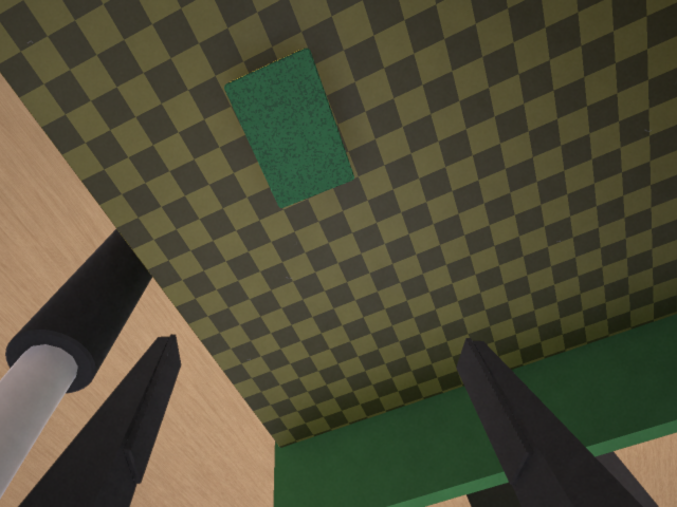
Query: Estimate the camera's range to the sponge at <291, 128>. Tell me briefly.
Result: 0.296 m.
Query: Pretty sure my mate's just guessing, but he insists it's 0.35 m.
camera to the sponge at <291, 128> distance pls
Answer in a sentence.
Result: That's 0.296 m.
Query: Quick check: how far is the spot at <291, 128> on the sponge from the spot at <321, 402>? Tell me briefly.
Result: Just about 0.338 m.
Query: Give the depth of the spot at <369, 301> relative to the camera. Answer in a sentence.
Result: The depth is 0.421 m.
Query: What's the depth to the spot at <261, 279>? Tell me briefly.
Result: Close to 0.392 m.
